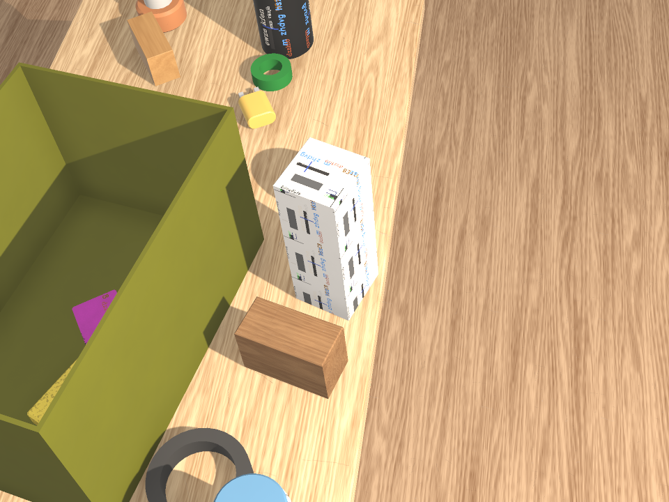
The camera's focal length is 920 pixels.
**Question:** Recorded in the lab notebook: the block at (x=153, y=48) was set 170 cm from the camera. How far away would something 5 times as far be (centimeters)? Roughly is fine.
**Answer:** 850

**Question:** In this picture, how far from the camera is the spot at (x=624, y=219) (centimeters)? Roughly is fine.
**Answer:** 264

